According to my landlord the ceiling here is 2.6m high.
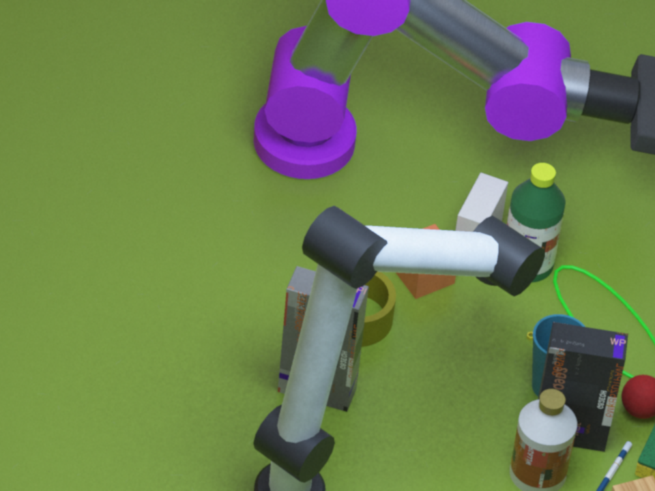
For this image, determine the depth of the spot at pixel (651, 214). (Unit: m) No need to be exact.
3.8
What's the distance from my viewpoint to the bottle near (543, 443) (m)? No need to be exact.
3.4
